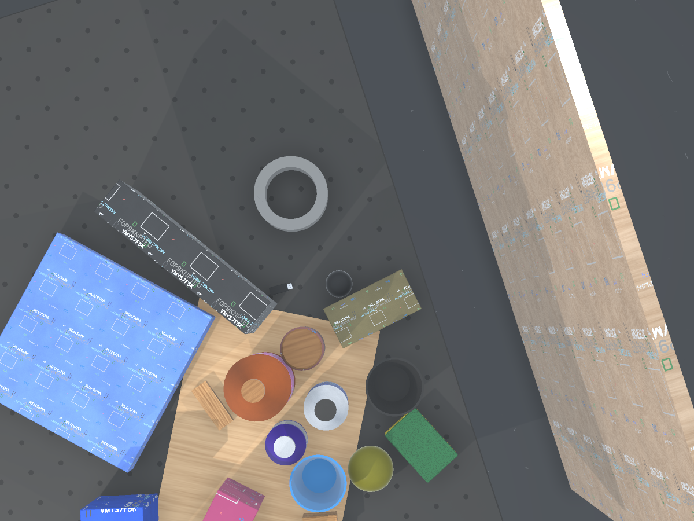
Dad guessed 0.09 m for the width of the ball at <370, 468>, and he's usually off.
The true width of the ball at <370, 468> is 0.06 m.
